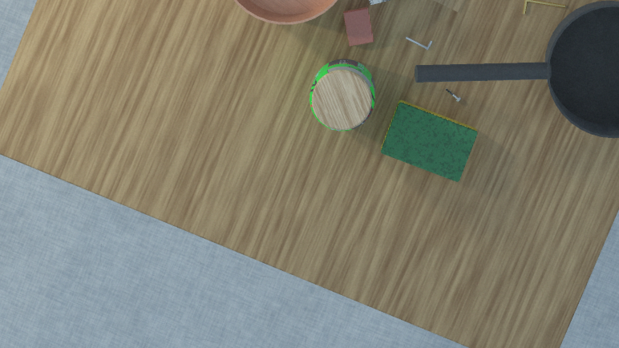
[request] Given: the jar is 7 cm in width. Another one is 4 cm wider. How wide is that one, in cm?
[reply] 11 cm.
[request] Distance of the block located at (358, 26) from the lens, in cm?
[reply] 286 cm.
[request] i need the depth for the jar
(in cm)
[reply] 278 cm.
